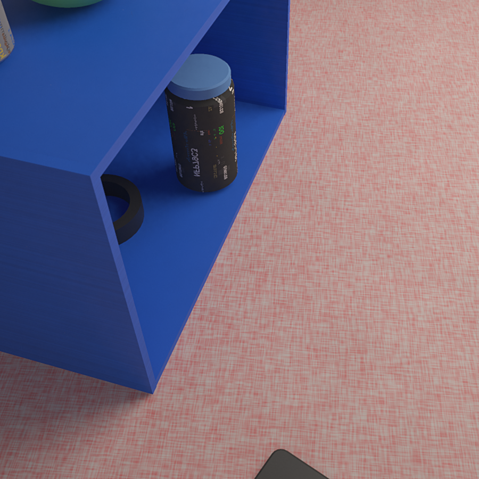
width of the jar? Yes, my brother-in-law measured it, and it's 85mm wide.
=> 85mm
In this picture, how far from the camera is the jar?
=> 754mm
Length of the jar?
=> 184mm
